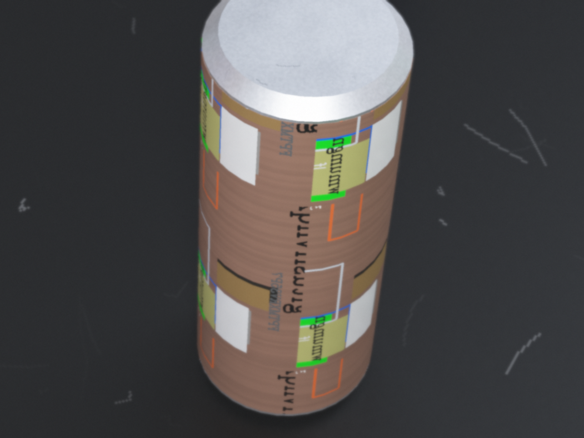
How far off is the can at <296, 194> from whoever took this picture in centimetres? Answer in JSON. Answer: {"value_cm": 44.7}
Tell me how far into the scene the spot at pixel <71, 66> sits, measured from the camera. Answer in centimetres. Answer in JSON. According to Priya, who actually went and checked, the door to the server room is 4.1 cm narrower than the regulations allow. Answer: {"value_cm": 61.7}
